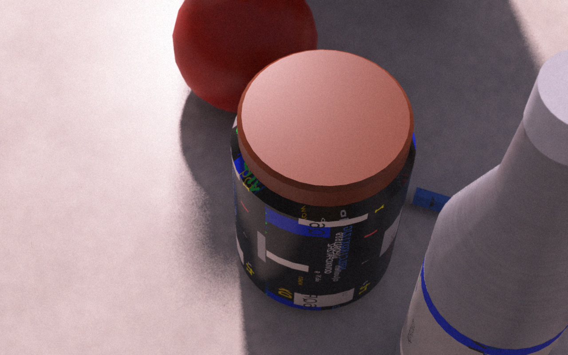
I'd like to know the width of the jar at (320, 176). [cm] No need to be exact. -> It measures about 8 cm.
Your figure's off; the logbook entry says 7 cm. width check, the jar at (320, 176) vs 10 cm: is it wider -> No.
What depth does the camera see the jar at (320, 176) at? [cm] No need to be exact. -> The camera is 33 cm from the jar at (320, 176).
